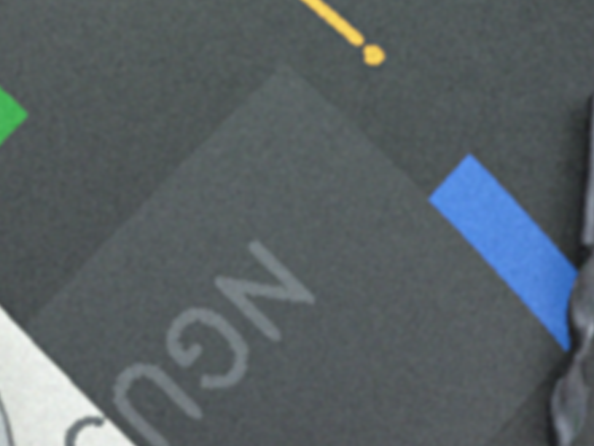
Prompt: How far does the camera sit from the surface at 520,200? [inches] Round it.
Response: 7

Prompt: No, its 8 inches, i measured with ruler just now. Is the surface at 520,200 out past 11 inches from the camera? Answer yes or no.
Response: no

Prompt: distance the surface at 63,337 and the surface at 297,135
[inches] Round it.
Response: 4

